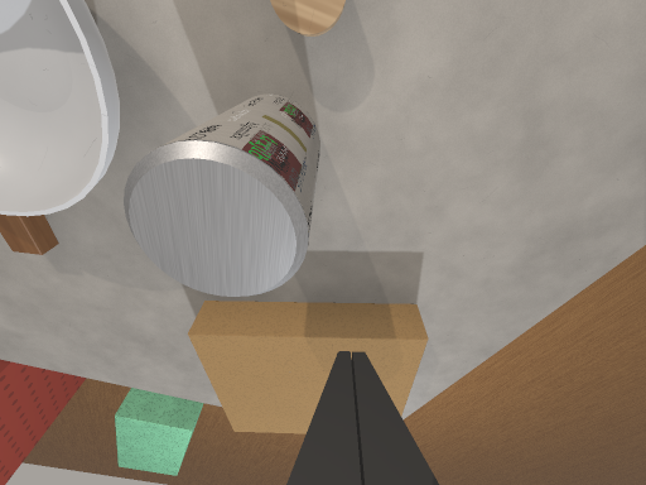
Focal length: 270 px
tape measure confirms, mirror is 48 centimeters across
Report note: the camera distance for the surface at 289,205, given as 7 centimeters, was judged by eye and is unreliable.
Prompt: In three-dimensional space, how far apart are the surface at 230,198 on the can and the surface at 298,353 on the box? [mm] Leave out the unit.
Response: 220

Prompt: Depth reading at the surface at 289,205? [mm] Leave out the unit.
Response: 89

